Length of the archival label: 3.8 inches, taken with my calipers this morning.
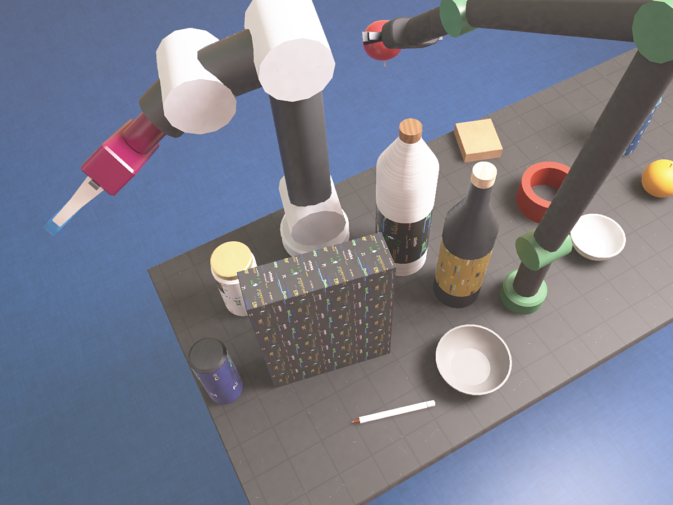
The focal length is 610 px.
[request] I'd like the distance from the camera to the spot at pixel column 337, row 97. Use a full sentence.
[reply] The camera is separated from the spot at pixel column 337, row 97 by 95.8 inches.
